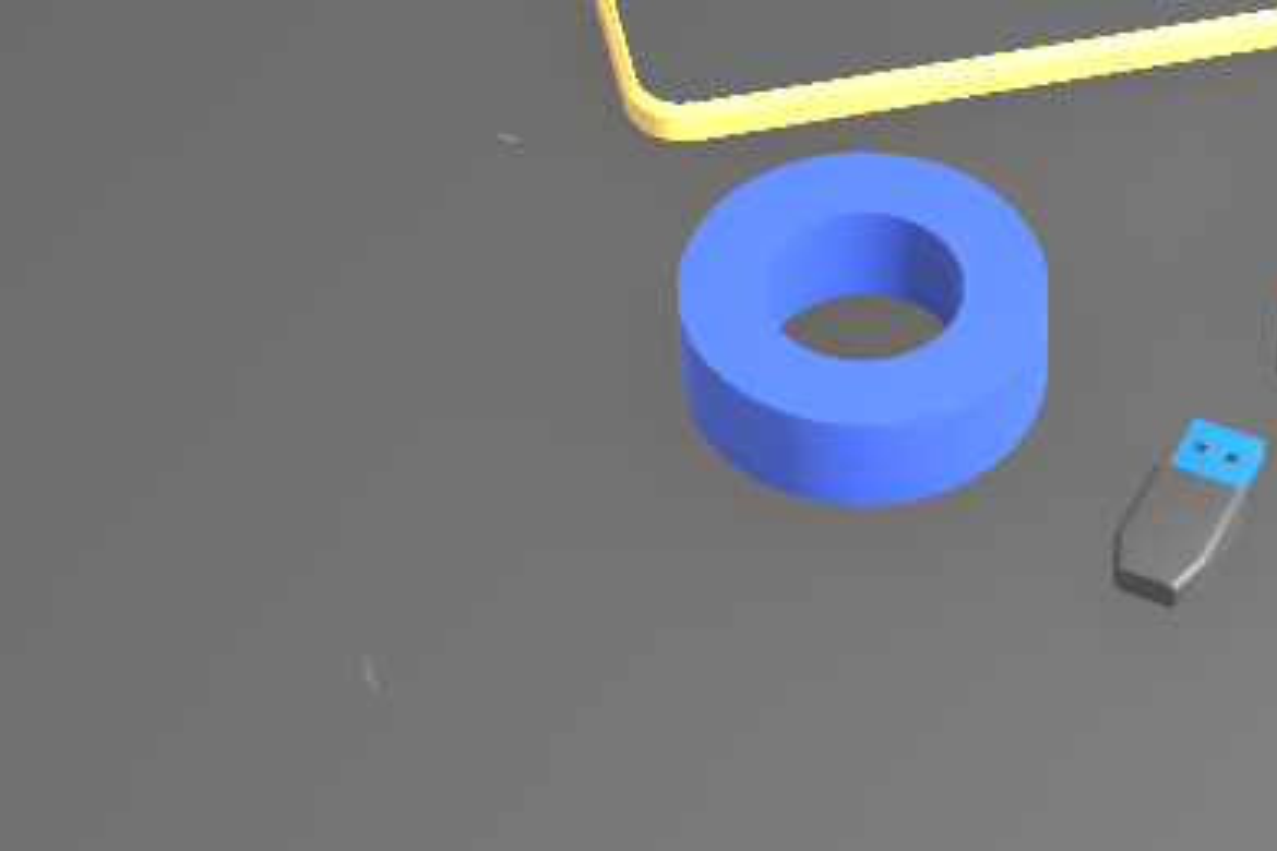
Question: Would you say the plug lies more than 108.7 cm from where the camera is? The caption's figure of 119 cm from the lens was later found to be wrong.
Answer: no

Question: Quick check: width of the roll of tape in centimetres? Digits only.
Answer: 5.7

